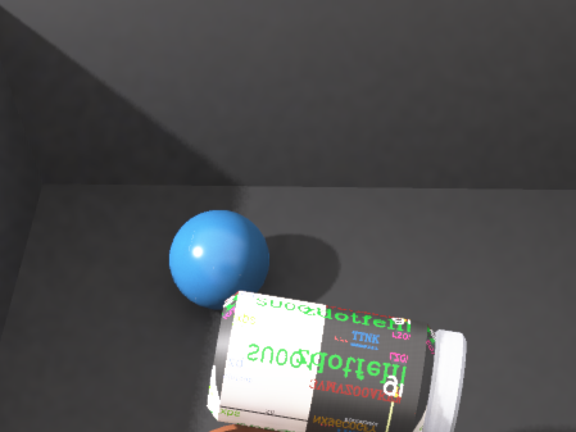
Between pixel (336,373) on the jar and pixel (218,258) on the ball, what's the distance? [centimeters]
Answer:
18.6
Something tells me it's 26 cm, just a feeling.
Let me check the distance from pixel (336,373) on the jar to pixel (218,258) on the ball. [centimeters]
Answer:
18.6
